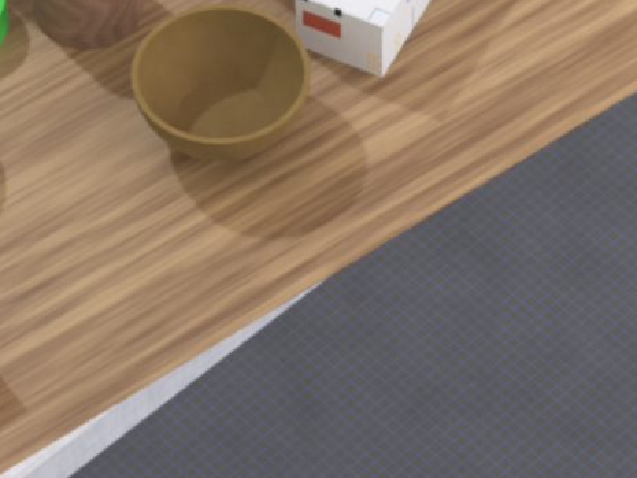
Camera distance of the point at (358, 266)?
The point at (358, 266) is at a depth of 2.61 m.

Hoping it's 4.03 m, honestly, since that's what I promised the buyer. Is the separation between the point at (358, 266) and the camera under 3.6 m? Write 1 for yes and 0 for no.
1

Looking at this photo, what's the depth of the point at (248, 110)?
The distance between the lens and the point at (248, 110) is 1.75 m.

